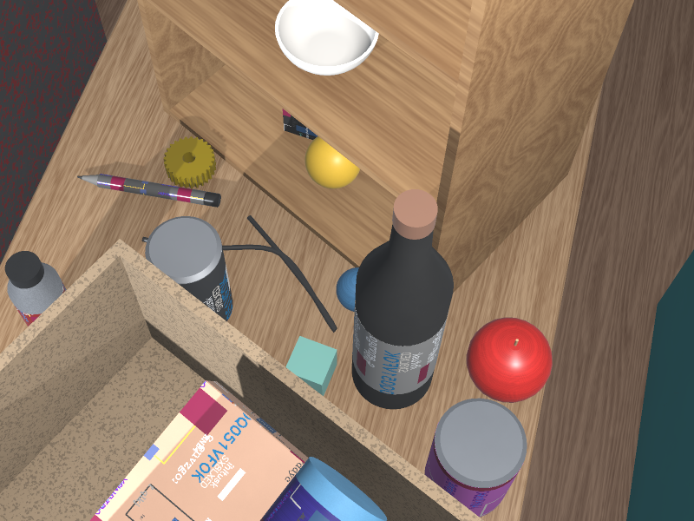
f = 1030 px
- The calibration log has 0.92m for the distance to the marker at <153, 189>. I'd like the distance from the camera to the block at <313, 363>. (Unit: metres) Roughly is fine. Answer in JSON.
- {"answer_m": 0.82}
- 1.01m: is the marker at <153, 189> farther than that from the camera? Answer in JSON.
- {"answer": false}
